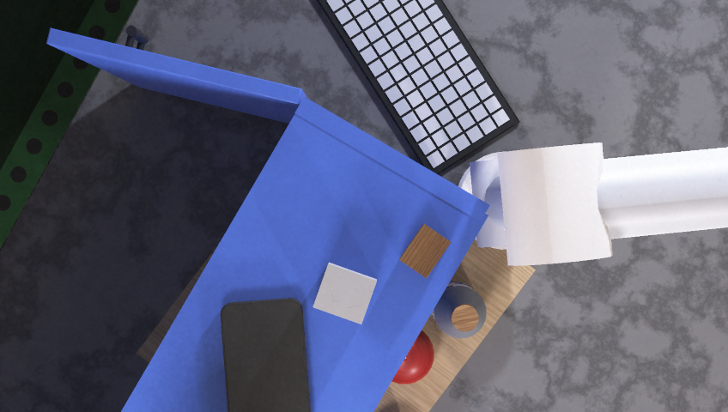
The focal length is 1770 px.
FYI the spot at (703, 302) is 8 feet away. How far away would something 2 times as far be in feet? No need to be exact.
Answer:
That comes to 16 feet.
